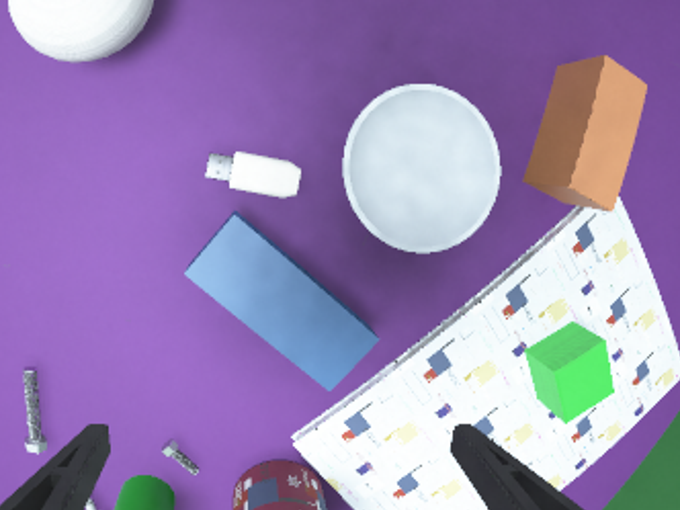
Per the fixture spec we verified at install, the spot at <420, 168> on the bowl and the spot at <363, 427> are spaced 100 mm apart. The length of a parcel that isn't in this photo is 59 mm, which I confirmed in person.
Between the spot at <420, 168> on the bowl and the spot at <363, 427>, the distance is 100 mm.
